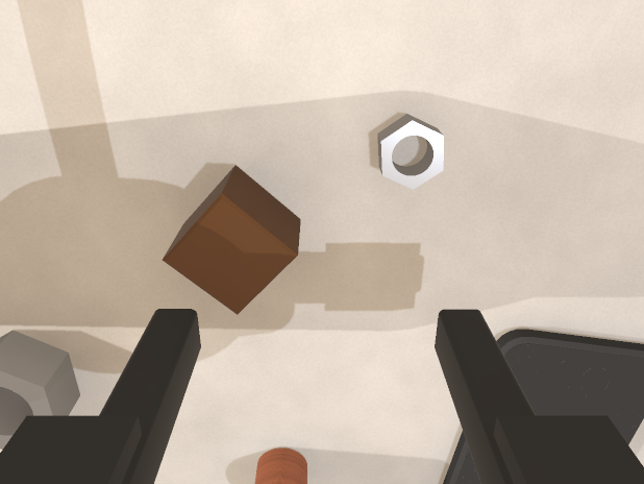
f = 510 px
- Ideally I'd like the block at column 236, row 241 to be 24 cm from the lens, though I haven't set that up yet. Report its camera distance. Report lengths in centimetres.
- 14.8 centimetres.
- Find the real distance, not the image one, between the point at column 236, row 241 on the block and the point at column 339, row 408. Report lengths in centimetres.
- 10.3 centimetres.
